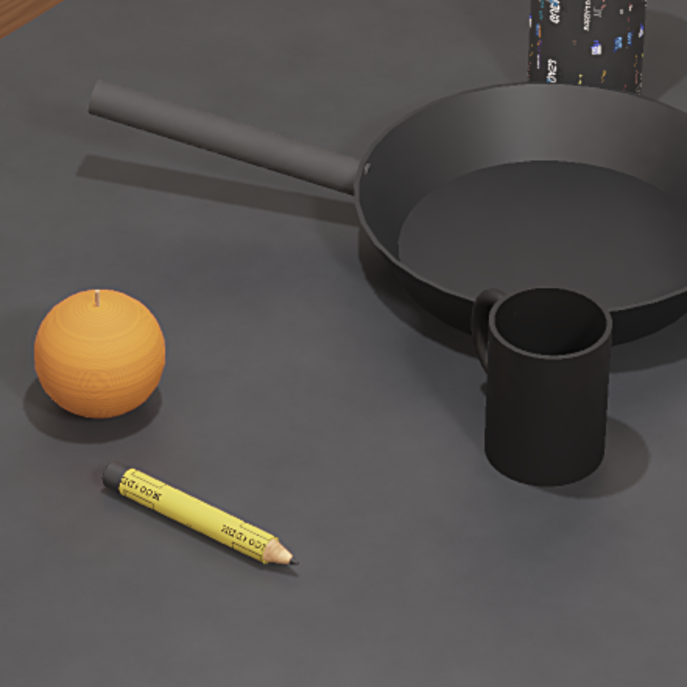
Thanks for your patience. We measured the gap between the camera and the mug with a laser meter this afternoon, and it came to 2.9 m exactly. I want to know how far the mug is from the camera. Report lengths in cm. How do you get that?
Depth = 290.0 cm, as given
There's nothing to calculate: the depth is 290.0 cm.
